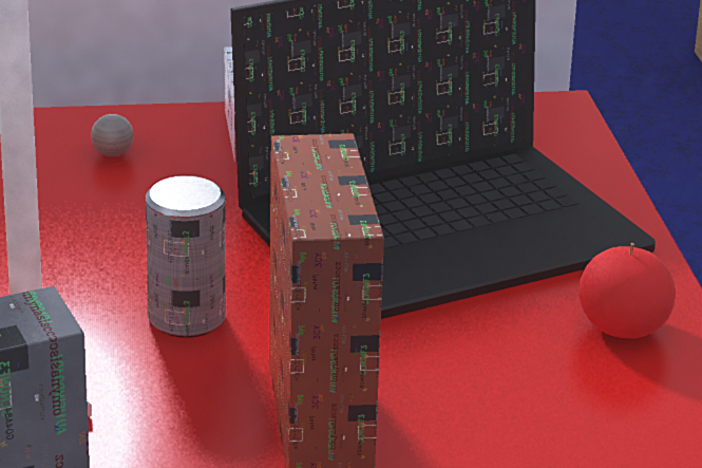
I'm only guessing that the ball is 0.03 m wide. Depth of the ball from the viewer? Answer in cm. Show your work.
Physical size ≈ 4.2 cm
Edges: (97, 150), (127, 120)
Size in the image = sqrt((127 - 97)^2 + (150 - 120)^2) = 42 px
Focal length ≈ 1850 px
Depth = focal length * physical size / size in the image = 1850 * 4.2 / 42 = 185.0 cm
